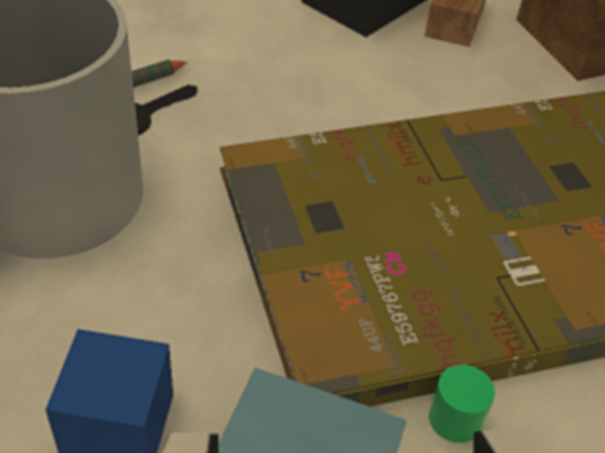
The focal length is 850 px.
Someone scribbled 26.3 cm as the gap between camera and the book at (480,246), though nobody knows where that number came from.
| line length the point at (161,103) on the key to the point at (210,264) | 10.5 cm |
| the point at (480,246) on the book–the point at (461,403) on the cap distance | 8.1 cm |
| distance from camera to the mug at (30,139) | 29.9 cm |
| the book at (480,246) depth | 34.7 cm |
